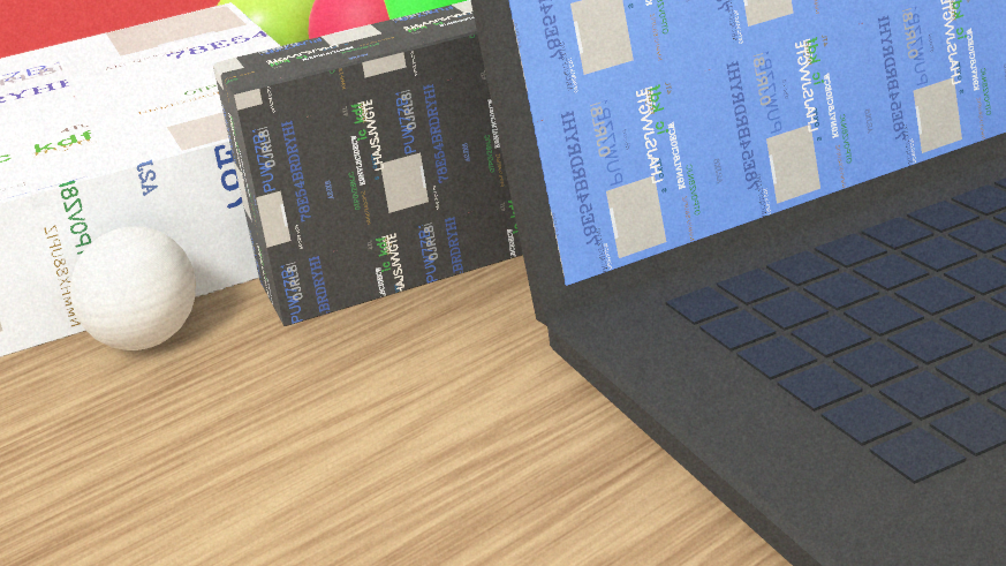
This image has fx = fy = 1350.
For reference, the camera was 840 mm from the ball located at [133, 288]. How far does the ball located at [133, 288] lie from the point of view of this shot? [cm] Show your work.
Distance ≈ 84.0 cm (as stated)
Answer: 84.0 cm
